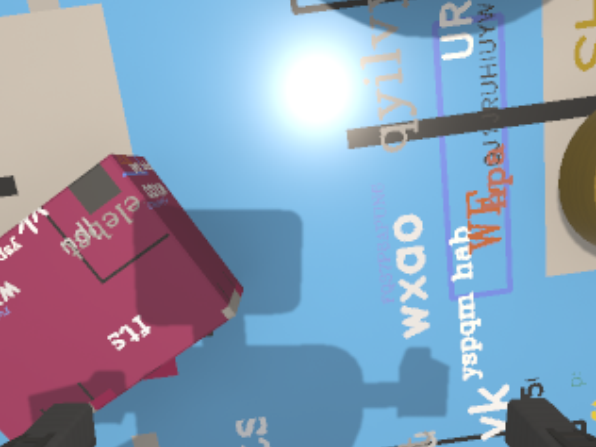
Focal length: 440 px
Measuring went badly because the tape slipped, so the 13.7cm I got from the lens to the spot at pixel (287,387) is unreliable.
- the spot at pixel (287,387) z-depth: 16.9cm
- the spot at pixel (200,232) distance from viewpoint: 15.9cm
